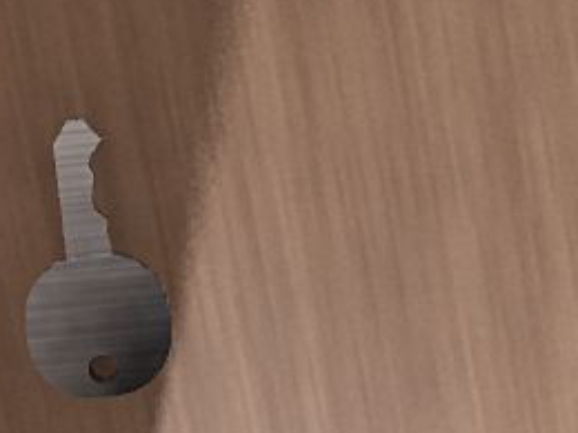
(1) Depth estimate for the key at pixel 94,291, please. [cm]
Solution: 11.7 centimetres
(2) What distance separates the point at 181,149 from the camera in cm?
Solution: 11.9 centimetres
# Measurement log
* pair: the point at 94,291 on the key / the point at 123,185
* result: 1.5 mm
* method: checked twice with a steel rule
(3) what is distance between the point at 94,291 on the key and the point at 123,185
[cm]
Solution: I think there's been a mix-up: it looks like 1.5 centimetres, not 1.5 mm.
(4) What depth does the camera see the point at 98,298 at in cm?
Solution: 11.7 centimetres
